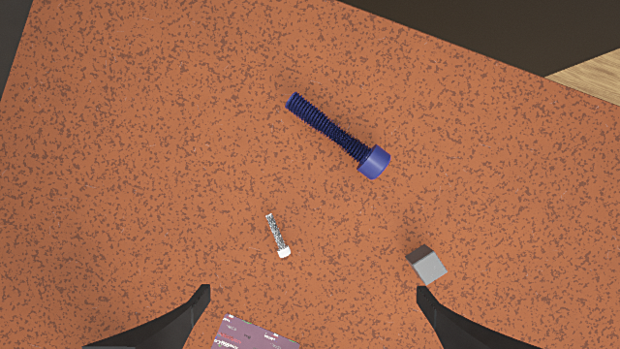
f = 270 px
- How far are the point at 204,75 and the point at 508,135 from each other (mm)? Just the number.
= 316
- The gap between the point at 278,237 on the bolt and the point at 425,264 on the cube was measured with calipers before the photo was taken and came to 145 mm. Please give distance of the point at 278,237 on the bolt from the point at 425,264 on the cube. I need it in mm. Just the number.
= 145
